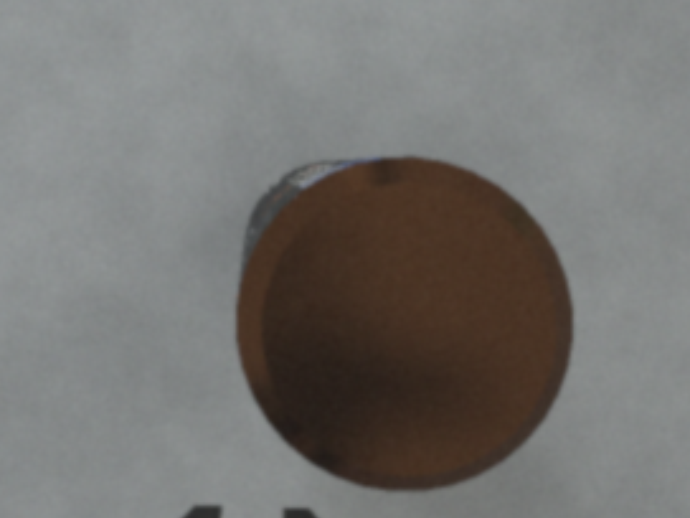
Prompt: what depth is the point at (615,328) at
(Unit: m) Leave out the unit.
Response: 0.28

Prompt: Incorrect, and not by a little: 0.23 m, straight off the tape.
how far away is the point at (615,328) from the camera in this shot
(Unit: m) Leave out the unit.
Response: 0.23

